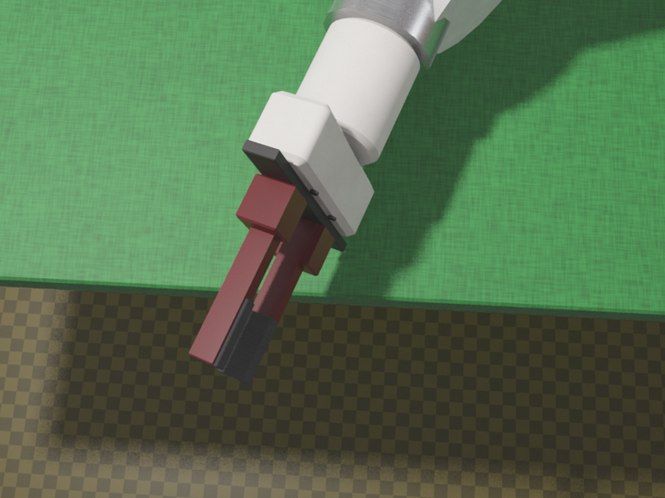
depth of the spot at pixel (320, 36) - 0.55 metres
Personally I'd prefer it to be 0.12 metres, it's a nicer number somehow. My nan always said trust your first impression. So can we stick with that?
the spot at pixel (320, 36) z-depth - 0.55 metres
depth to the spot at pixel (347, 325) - 1.44 metres
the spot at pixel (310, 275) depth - 0.52 metres
